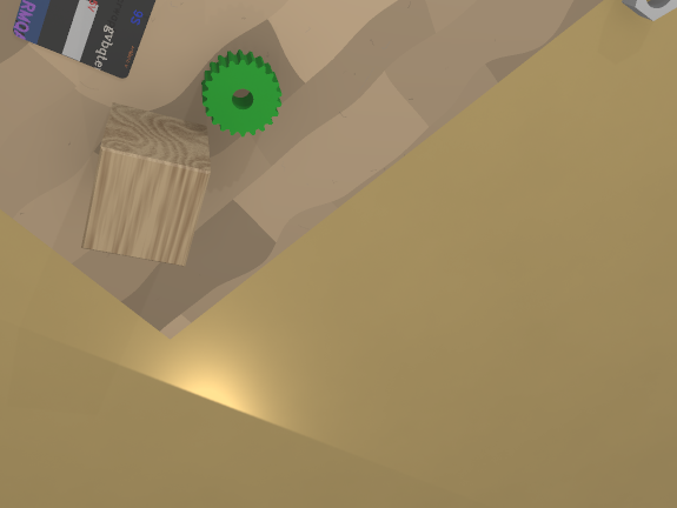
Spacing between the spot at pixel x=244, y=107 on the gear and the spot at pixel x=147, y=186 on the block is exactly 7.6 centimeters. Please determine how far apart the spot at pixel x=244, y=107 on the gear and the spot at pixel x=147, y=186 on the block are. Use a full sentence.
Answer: The vector from the spot at pixel x=244, y=107 on the gear to the spot at pixel x=147, y=186 on the block has a length of 7.6 centimeters.
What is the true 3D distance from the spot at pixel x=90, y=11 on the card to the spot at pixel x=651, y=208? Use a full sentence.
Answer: Measured in 3D, the distance from the spot at pixel x=90, y=11 on the card to the spot at pixel x=651, y=208 is 39.7 centimeters.
